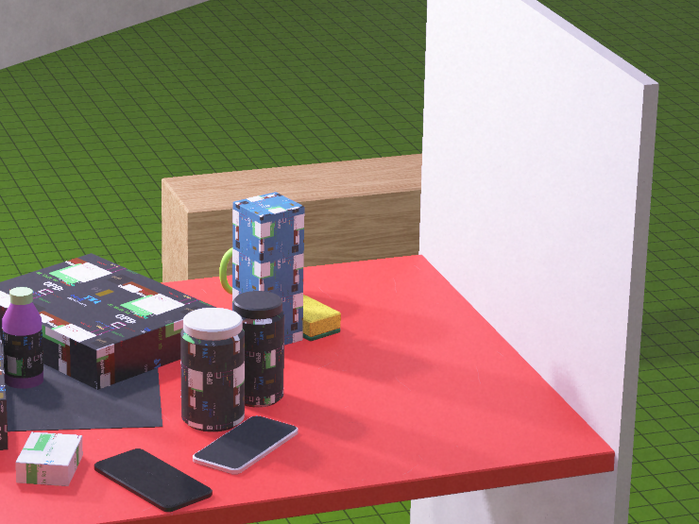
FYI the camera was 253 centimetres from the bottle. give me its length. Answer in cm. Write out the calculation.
Distance = 253.0 cm (your figure)
Endpoints: (20, 287), (24, 388)
Size in pixels = √((24 - 20)² + (388 - 287)²) = 101 px
Focal length ≈ 2420 px
Physical size = distance · size in pixels / focal length = 253.0 · 101 / 2420 = 10.6 cm
